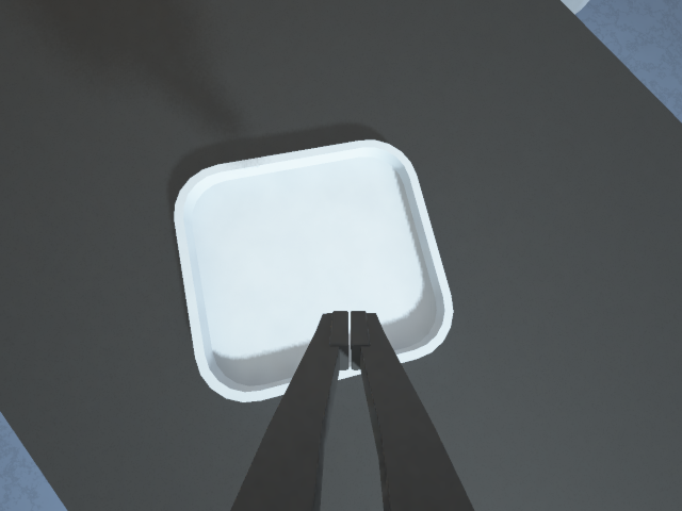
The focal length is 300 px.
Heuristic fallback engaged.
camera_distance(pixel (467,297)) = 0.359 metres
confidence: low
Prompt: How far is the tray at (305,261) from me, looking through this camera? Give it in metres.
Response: Roughly 0.261 metres

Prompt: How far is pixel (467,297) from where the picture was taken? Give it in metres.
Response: Roughly 0.271 metres

